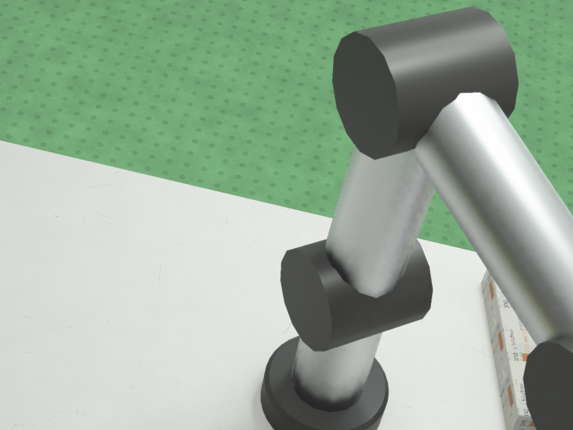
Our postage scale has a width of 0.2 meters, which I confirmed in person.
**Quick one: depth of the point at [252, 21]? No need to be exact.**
The point at [252, 21] sits about 2.78 meters away.

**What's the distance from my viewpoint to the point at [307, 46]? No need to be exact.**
Maybe 2.75 meters.

